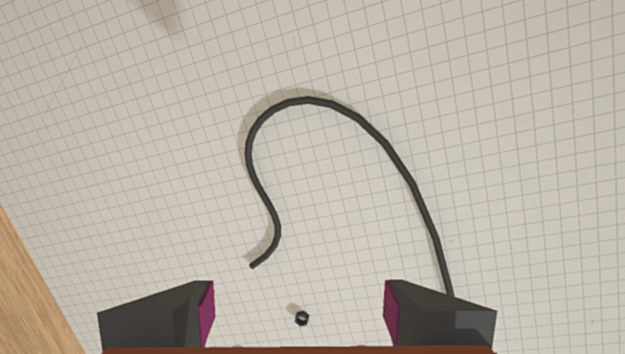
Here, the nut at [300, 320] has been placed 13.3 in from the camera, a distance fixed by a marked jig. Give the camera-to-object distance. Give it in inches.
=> 13.3 in
